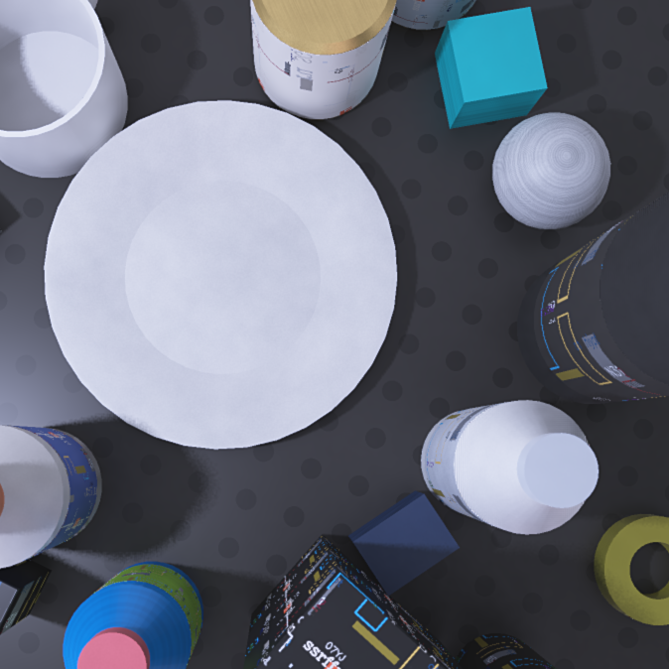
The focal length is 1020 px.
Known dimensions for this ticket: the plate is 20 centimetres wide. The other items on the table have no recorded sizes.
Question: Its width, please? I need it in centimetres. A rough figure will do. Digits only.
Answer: 20

